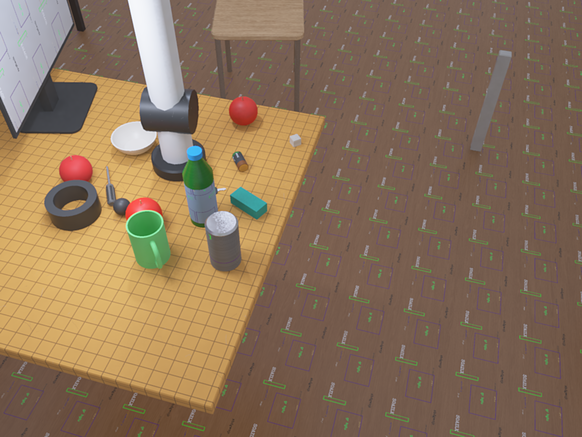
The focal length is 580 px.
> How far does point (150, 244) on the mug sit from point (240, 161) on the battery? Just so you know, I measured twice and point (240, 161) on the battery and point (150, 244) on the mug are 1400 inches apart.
About 13.7 inches, going by the photo. Is 1400 inches a typo?
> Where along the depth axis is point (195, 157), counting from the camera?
It's roughly 45.8 inches from the lens.
